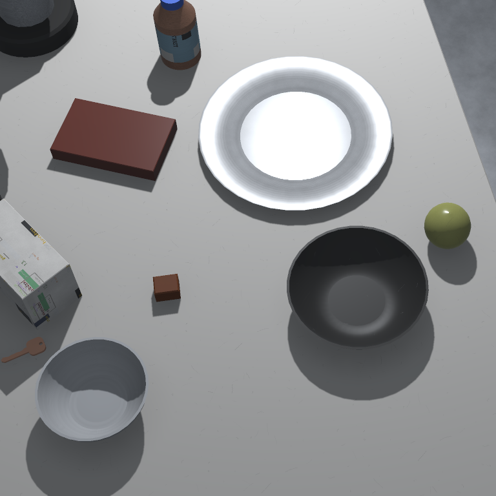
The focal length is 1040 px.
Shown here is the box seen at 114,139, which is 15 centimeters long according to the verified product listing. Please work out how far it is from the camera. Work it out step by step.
Physical size = 15.0 cm (given)
Endpoints: (60, 127), (167, 150)
Size in pixels = √((167 − 60)² + (150 − 127)²) = 109 px
Distance = focal length × physical size / size in pixels = 1040 × 15.0 / 109 = 143.1 cm
